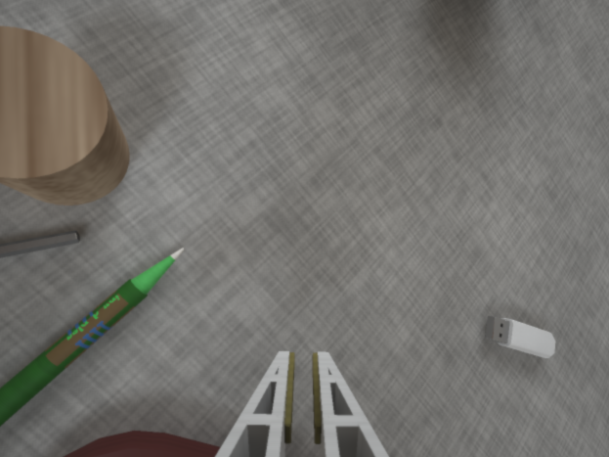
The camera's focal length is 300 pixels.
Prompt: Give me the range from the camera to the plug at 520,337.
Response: 165 mm

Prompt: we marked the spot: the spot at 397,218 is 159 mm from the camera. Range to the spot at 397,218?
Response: 159 mm

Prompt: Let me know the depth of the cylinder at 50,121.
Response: 76 mm

